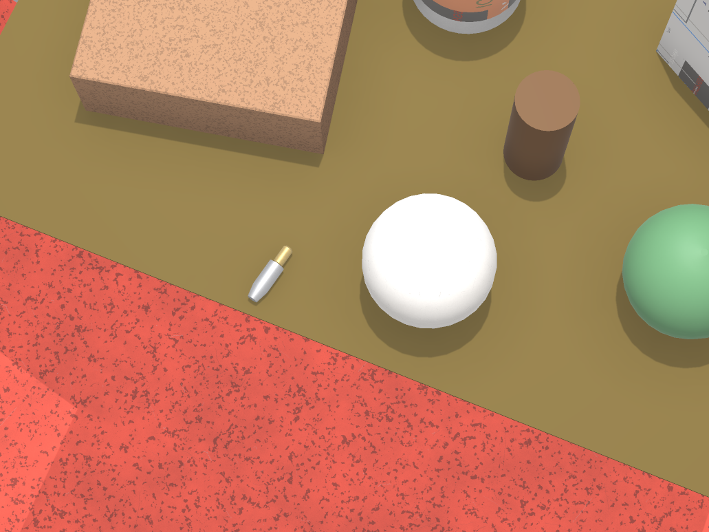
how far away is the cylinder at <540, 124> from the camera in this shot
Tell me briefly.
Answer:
The range from the camera to the cylinder at <540, 124> is 742 millimeters.
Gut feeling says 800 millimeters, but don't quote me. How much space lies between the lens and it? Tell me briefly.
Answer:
Measured from the camera, the cylinder at <540, 124> is 742 millimeters away.
